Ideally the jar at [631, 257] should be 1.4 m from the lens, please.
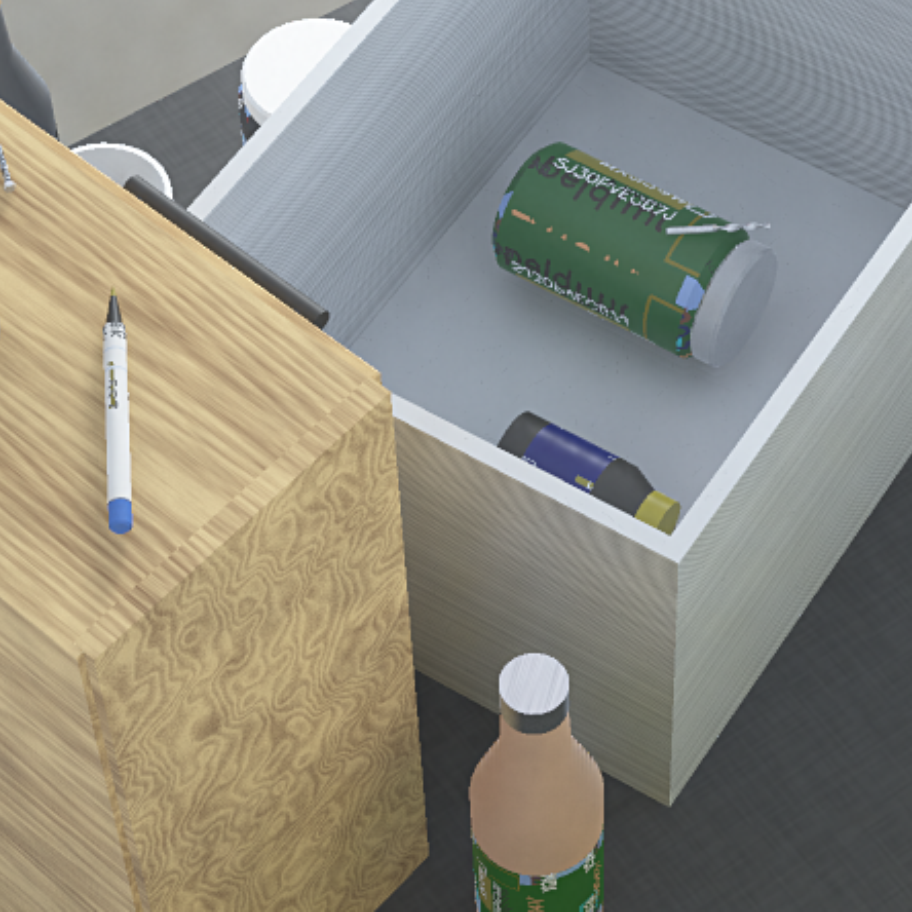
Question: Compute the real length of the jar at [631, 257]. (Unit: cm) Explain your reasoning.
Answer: Distance from the camera ≈ 179.7 cm
Edges: (508, 191), (760, 317)
Span in the image = √((760 - 508)² + (317 - 191)²) = 282 px
Focal length ≈ 3380 px
Actual span = distance from the camera · span in the image / focal length = 179.7 · 282 / 3380 = 15.0 cm
